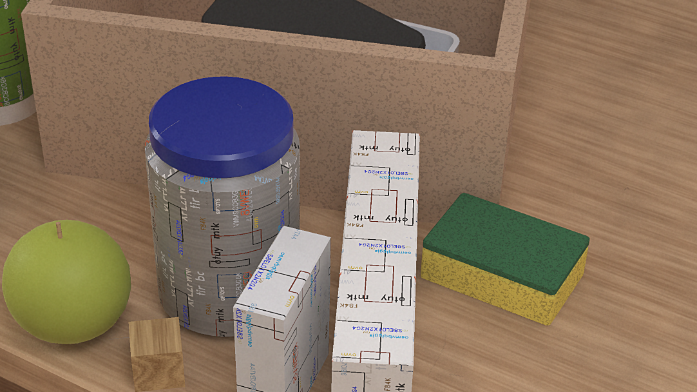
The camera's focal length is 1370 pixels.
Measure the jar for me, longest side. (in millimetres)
147 millimetres end to end.

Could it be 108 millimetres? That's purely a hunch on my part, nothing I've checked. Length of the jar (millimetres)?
Looks like 147 millimetres.

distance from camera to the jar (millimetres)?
Roughly 718 millimetres from the viewpoint.

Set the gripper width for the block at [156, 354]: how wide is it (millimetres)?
Looks like 28 millimetres.

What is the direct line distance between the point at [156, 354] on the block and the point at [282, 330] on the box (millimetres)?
About 95 millimetres apart.

